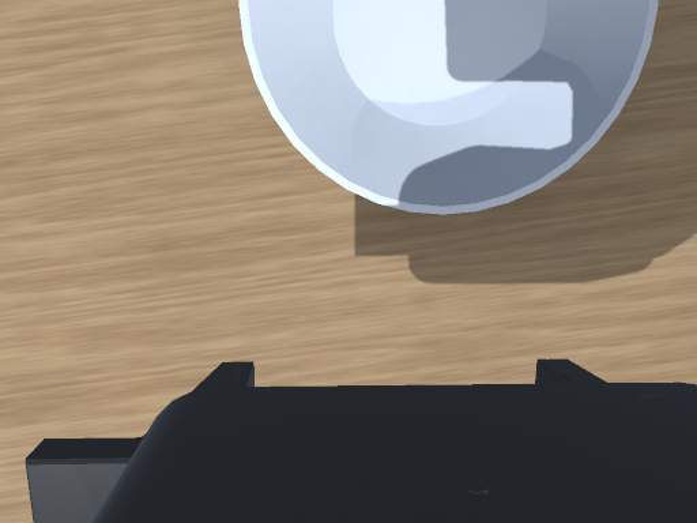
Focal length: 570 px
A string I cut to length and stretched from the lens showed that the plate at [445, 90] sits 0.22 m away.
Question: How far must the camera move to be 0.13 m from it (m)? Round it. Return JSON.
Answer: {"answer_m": 0.09}

